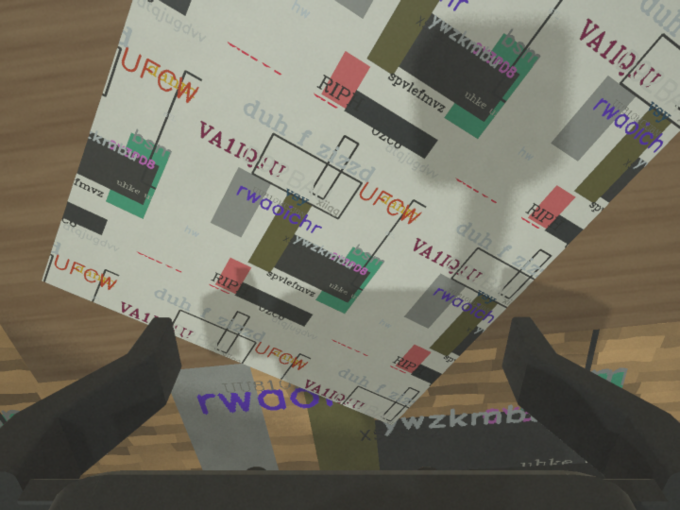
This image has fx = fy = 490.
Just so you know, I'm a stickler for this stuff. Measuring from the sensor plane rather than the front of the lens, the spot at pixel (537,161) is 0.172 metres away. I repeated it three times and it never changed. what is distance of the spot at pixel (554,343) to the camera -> Depth: 0.219 metres.
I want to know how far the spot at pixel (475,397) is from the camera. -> 0.238 metres from the camera.
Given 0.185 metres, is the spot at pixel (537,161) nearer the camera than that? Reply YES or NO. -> YES
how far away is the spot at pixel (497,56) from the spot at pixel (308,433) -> 0.196 metres
